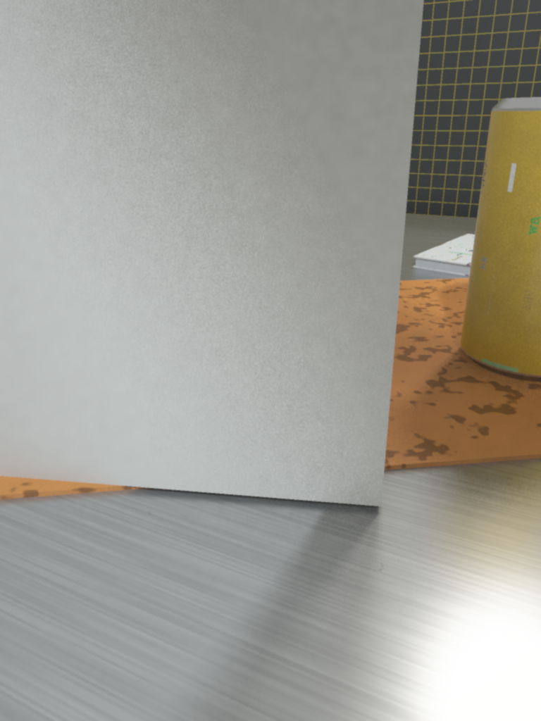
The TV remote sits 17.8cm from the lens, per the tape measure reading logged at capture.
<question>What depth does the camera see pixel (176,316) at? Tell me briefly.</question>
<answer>I'd estimate 16.9cm.</answer>
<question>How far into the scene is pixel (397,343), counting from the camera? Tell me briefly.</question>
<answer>Its depth is about 31.5cm.</answer>
